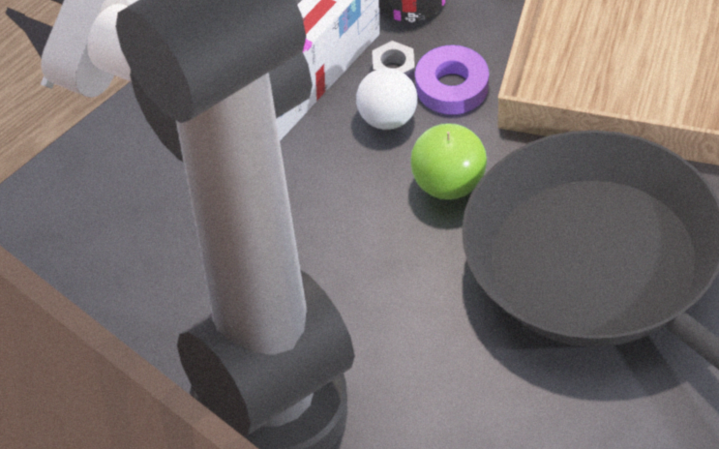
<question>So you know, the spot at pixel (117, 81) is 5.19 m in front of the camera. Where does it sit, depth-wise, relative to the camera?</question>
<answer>5.19 m</answer>
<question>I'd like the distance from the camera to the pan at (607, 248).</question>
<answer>4.11 m</answer>
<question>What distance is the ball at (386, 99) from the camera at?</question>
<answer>4.17 m</answer>
